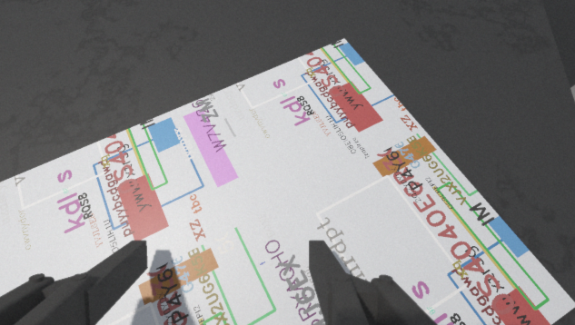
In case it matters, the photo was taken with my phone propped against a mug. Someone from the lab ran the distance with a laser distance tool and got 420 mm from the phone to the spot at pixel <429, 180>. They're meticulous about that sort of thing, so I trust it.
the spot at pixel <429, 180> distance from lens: 420 mm
